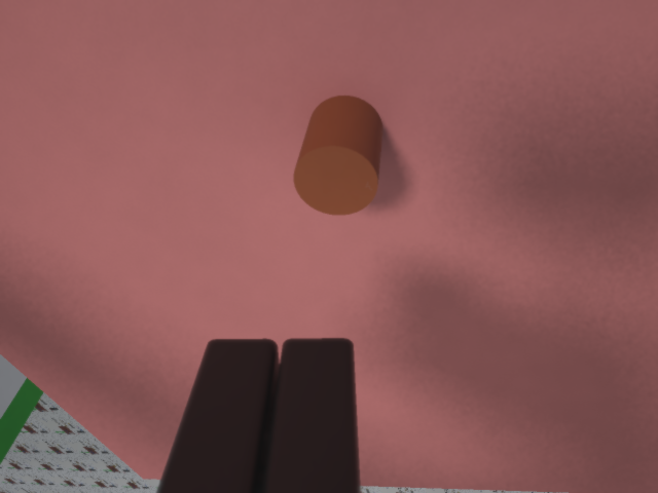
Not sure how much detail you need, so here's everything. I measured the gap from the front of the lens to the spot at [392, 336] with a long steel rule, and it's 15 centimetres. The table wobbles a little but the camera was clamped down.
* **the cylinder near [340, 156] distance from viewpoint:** 8.7 centimetres.
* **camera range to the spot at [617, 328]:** 13.5 centimetres.
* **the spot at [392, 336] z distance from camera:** 15 centimetres.
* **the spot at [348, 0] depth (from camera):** 8.6 centimetres.
